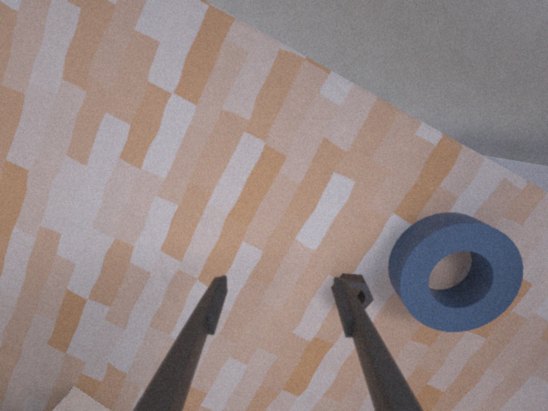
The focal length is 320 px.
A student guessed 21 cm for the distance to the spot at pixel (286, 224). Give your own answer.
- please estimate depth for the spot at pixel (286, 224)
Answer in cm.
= 17.4
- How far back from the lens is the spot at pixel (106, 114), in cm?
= 16.1
